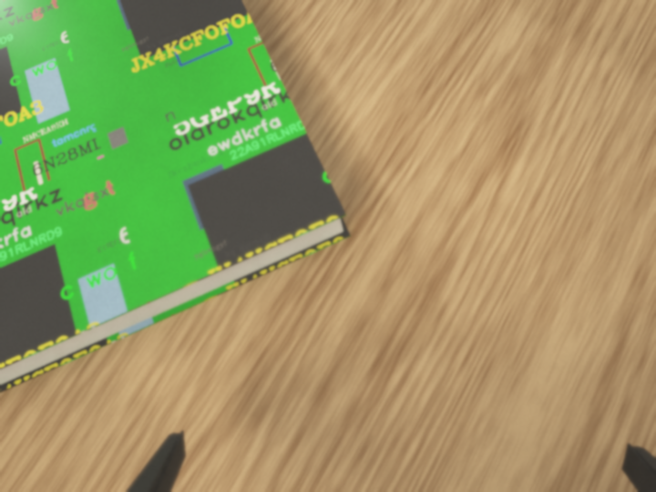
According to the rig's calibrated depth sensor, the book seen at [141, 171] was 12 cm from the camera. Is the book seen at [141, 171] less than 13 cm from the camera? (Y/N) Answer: Y
